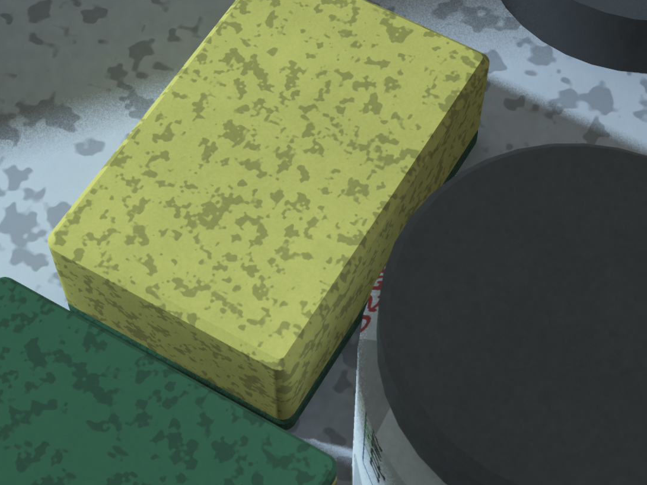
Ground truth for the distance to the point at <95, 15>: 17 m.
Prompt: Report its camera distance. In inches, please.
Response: That 17 m doesn't fit this picture. I'd estimate 17 inches.

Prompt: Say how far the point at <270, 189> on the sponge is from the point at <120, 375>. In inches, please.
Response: Around 2.4 inches

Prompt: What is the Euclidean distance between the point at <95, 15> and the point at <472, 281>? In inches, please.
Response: Around 8.4 inches

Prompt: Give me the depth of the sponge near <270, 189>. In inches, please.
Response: Around 14 inches

